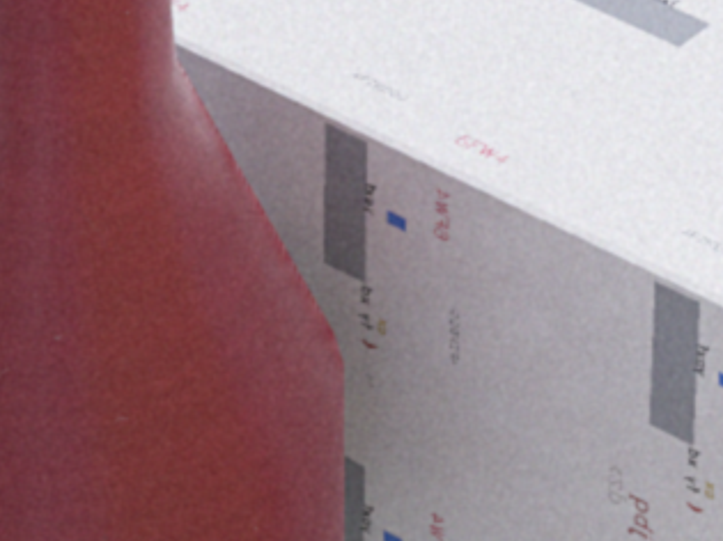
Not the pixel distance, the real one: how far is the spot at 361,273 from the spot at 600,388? 41 millimetres
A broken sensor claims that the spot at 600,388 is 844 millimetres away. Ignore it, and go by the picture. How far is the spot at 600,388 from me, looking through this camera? 901 millimetres
